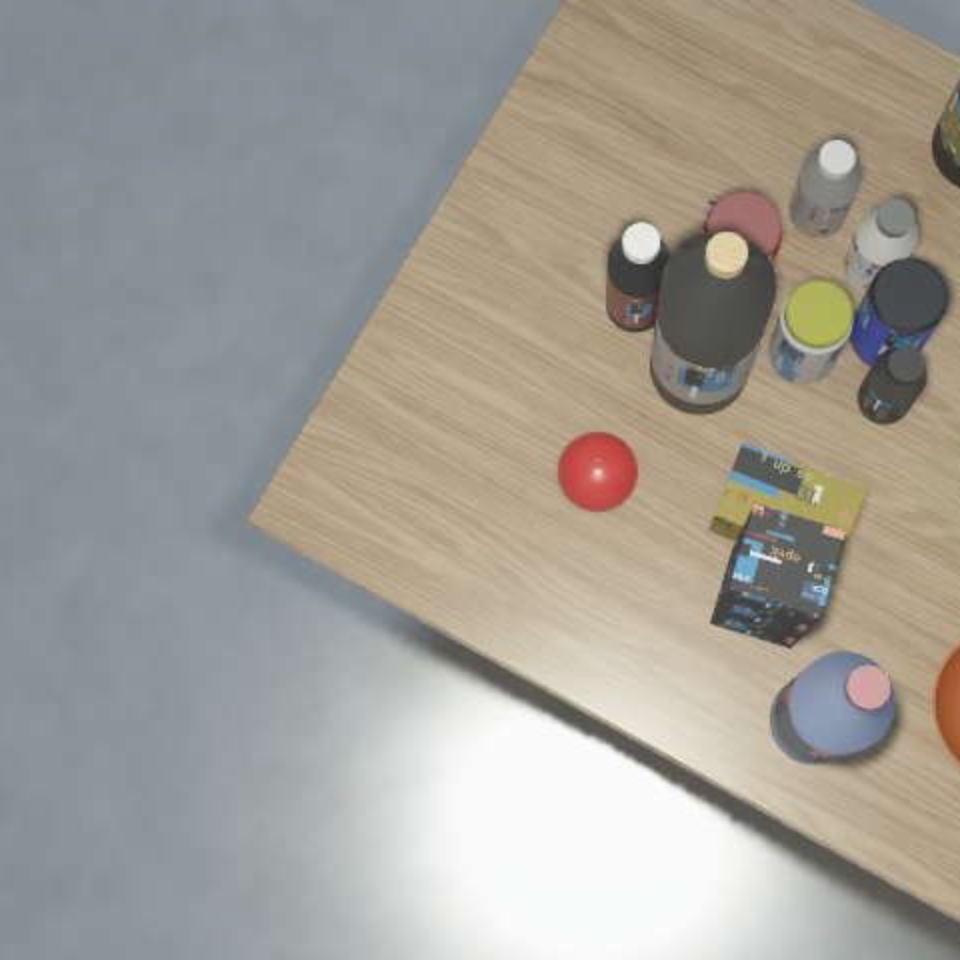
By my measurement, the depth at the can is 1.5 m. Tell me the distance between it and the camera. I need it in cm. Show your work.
Distance ≈ 150.0 cm (given)
So the depth is 150.0 cm.
